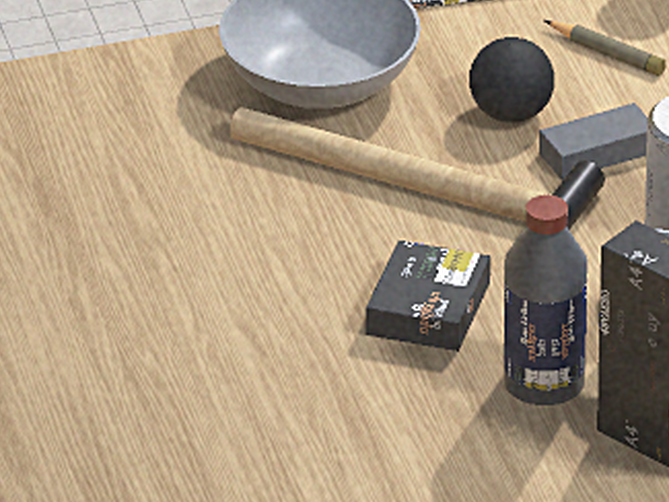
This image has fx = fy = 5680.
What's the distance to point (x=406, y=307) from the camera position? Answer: About 4.18 m
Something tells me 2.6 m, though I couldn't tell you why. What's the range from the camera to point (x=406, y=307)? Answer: About 4.18 m
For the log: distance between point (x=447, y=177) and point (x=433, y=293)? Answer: About 0.15 m
